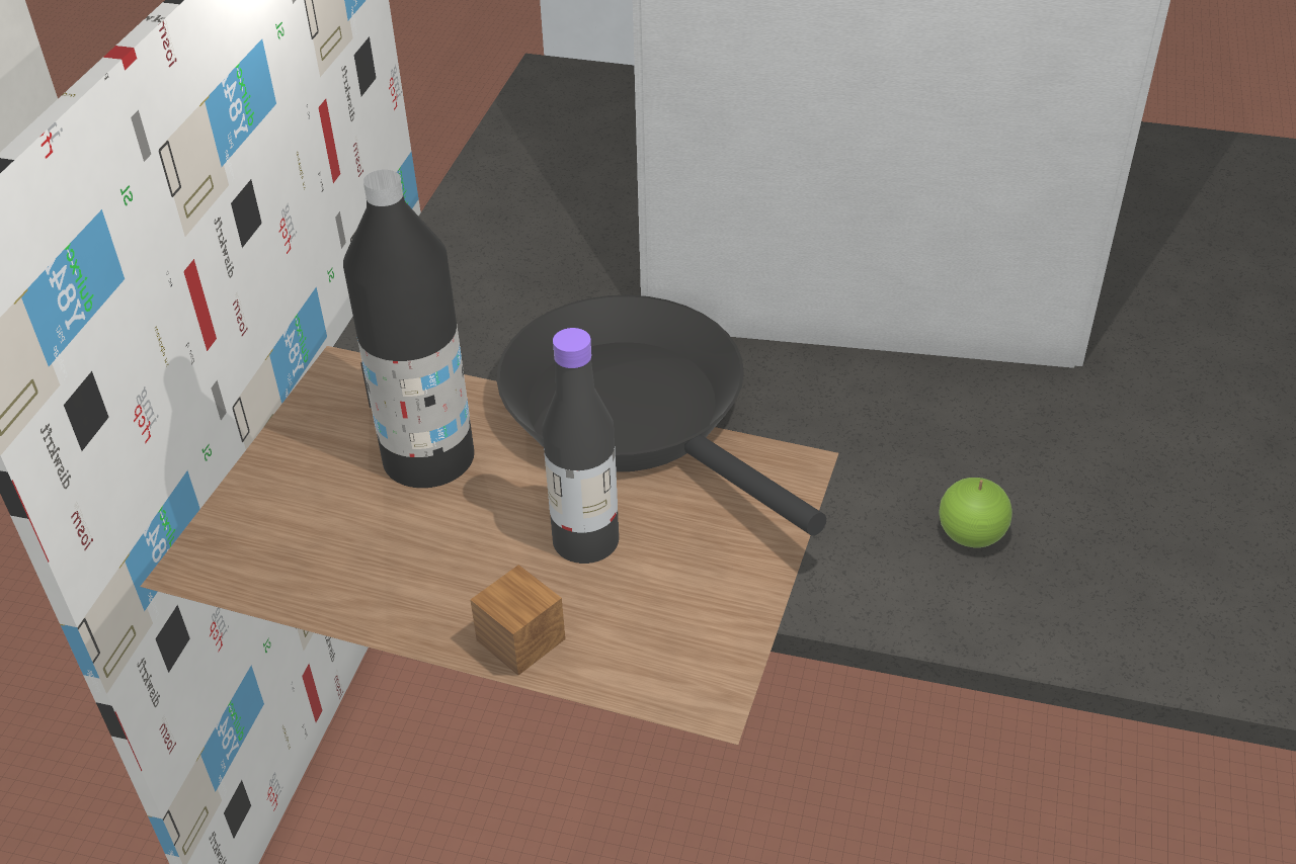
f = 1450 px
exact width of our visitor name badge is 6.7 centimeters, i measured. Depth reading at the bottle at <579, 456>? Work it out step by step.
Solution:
Physical size: about 5.9 cm
Edge pixels: (543, 448), (614, 442)
Size in pixels = sqrt((614 - 543)^2 + (448 - 442)^2) = 71 px
Depth = focal length * physical size / size in pixels = 1450 * 5.9 / 71 = 120.5 cm
